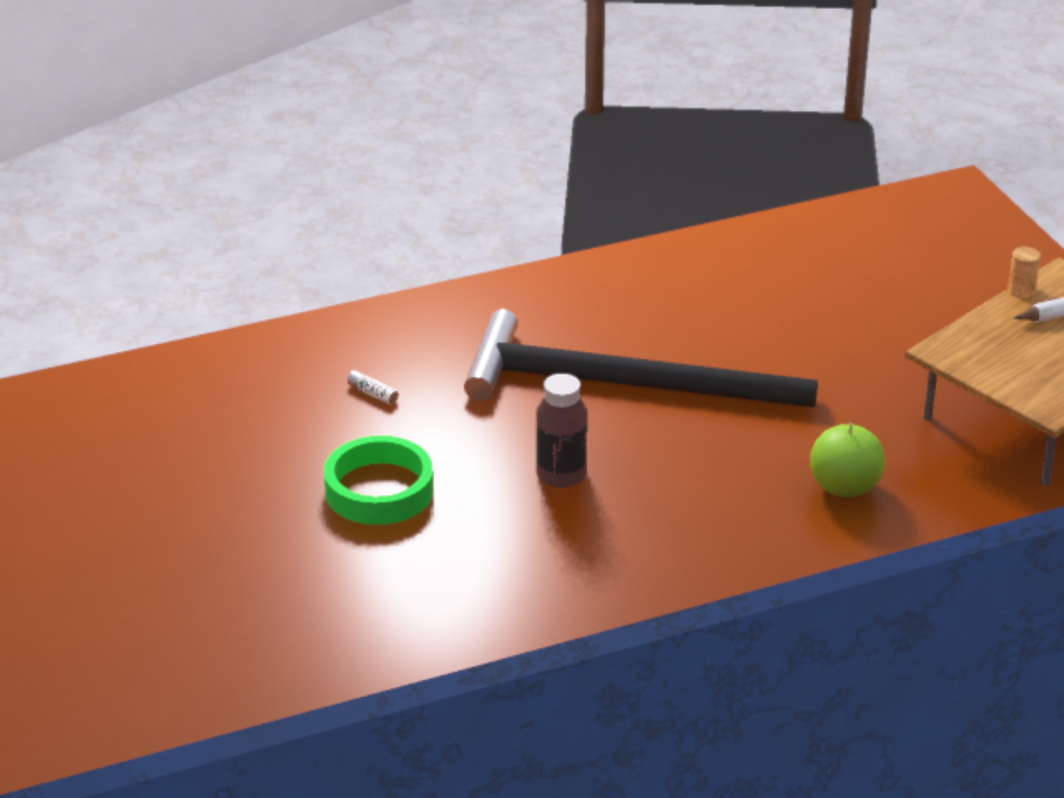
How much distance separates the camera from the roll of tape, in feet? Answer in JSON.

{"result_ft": 6.7}

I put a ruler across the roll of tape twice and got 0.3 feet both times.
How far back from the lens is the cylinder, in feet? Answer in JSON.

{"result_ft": 7.1}

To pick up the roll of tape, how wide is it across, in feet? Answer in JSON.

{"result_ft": 0.3}

